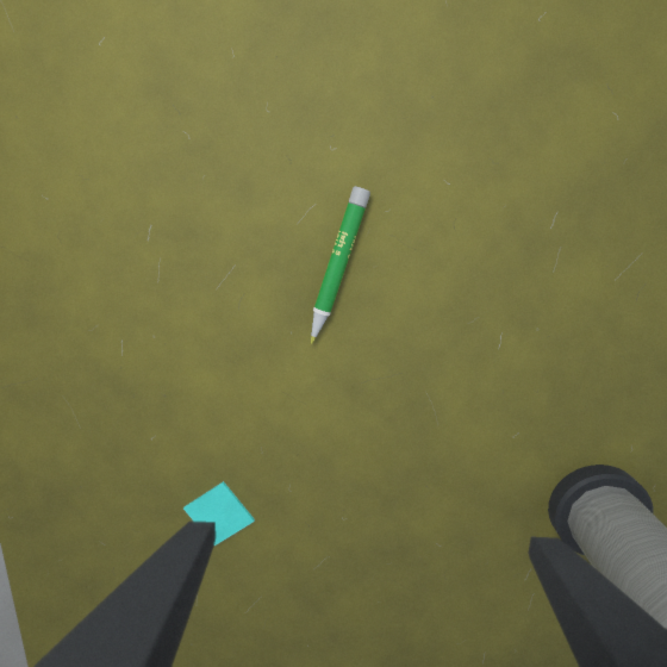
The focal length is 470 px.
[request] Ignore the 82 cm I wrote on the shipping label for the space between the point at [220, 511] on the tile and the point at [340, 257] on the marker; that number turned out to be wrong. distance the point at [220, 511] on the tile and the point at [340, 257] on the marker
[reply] 28.5 cm
